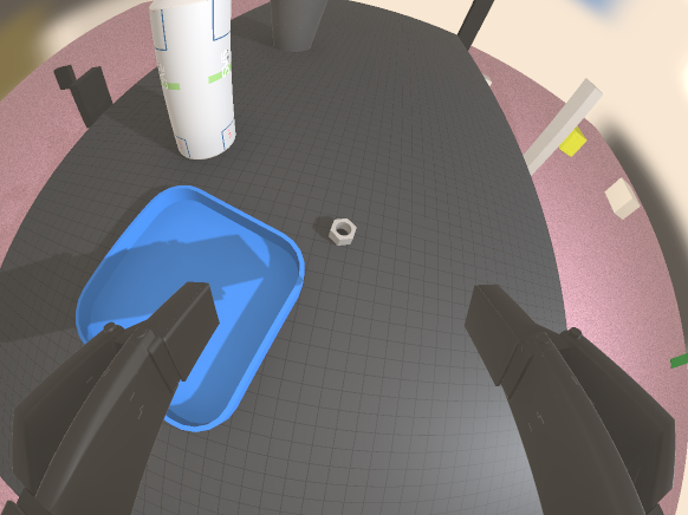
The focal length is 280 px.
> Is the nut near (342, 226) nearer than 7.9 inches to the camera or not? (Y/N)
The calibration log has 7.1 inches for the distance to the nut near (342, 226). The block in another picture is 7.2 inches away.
Y
